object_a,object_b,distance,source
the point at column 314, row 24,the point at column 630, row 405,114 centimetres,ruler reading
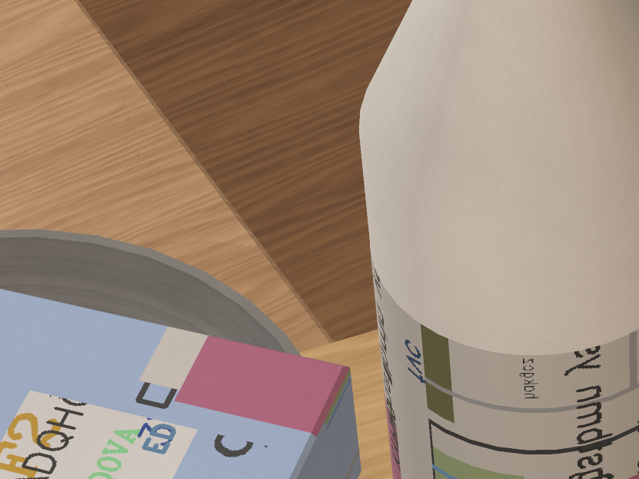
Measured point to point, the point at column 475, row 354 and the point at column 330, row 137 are 108 centimetres apart.
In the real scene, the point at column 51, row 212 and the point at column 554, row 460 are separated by 20 centimetres, point to point.
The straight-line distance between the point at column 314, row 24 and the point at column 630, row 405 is 114 centimetres.
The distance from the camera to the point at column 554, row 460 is 49 centimetres.
